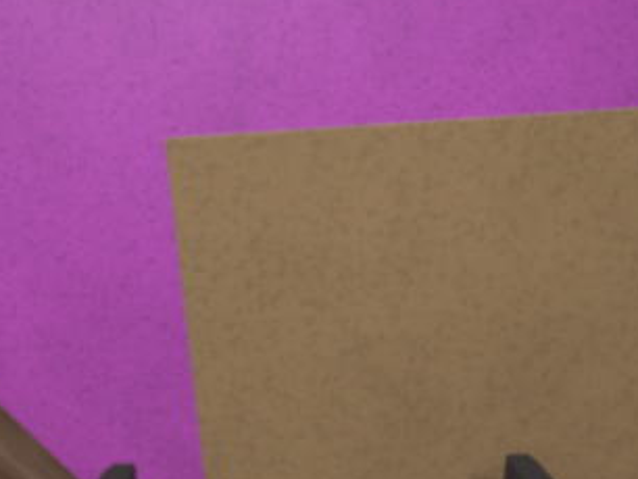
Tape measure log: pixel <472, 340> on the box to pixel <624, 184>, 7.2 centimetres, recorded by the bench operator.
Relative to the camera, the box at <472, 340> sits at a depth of 18.8 centimetres.
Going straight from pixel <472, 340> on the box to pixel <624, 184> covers 7.2 centimetres.
